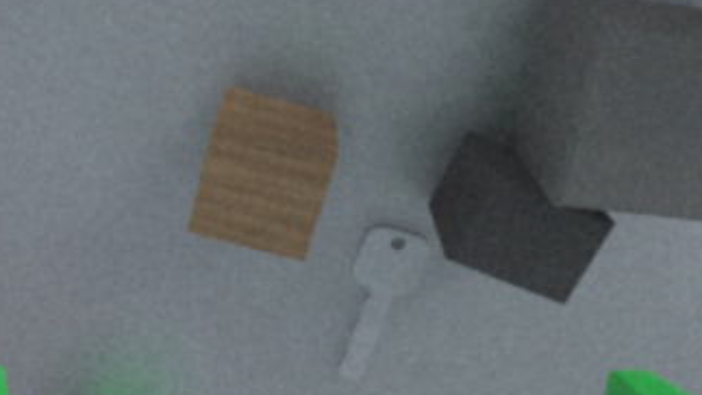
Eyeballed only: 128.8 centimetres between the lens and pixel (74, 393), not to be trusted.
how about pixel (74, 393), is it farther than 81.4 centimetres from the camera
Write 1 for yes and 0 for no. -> 0
